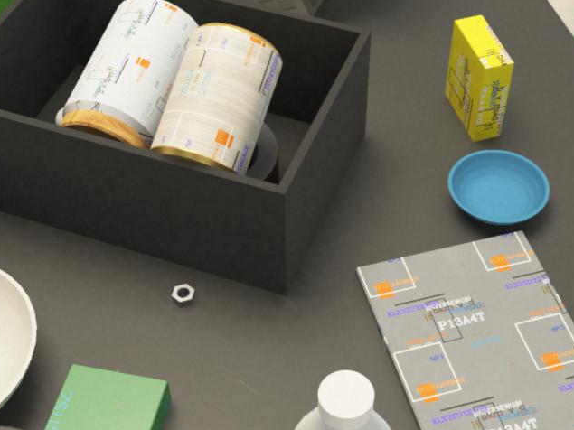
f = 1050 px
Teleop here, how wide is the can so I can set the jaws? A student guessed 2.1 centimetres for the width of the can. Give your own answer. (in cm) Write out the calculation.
Distance from the camera ~ 79.6 cm
Edge pixels: (174, 82), (265, 112)
Apparent size = sqrt((265 - 174)**2 + (112 - 82)**2) = 96 px
Real size = distance from the camera * apparent size / focal length = 79.6 * 96 / 1050 = 7.3 cm
